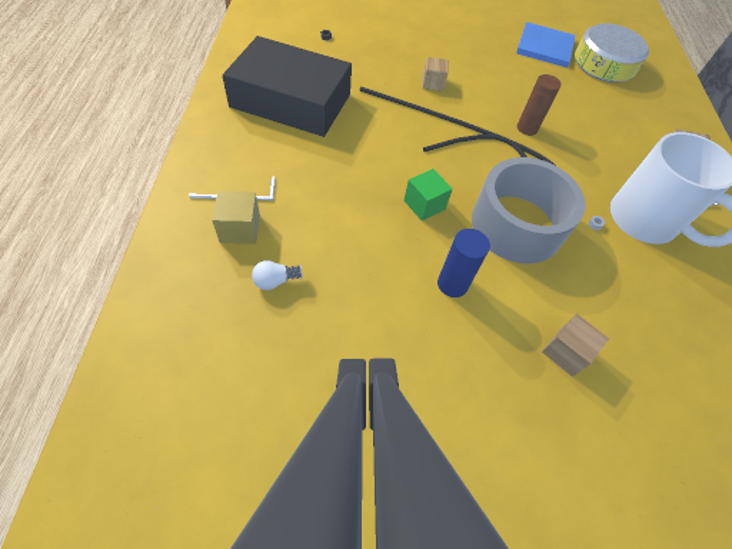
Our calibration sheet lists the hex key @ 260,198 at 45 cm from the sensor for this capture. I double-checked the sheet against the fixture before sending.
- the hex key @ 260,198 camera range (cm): 45
